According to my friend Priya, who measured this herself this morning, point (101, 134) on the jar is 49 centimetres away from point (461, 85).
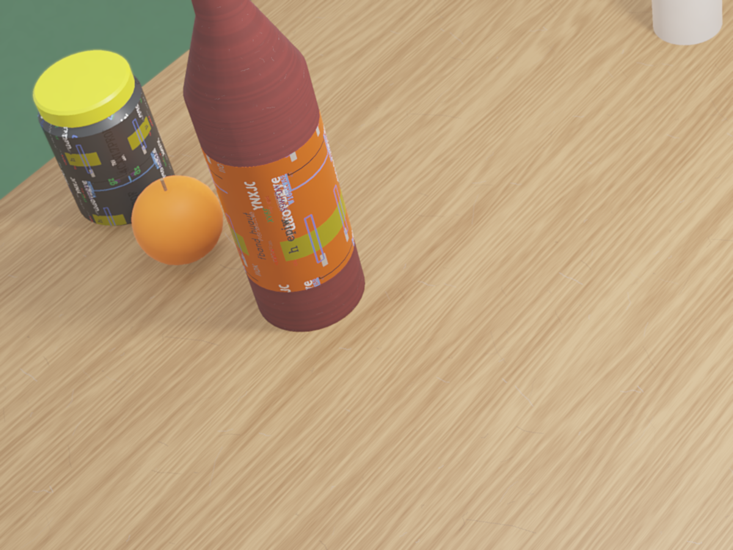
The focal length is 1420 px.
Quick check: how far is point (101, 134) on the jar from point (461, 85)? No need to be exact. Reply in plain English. The Euclidean distance from point (101, 134) on the jar to point (461, 85) measures 49 centimetres.
